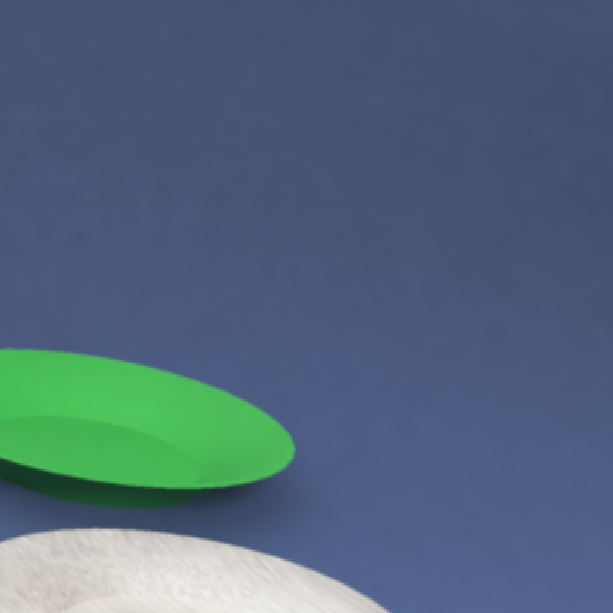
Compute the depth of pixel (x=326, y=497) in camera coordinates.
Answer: About 43.2 in.
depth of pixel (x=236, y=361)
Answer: About 49.3 in.
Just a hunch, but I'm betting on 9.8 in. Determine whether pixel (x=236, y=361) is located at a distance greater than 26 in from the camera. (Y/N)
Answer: Y.
